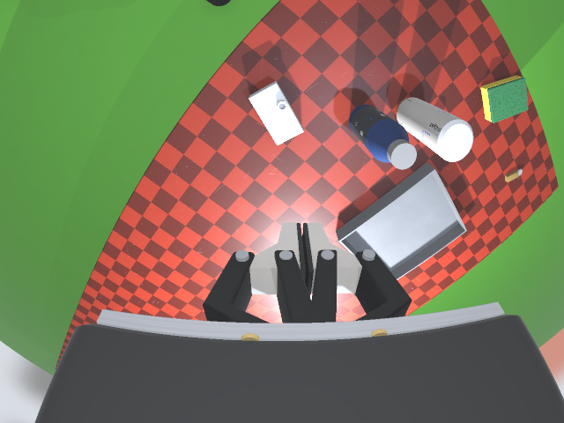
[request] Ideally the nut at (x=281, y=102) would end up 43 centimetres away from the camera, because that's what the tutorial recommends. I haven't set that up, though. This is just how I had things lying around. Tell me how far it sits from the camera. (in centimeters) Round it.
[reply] The depth is 35 centimetres.
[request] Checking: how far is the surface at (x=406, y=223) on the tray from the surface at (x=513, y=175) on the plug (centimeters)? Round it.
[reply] About 26 centimetres, straight-line.
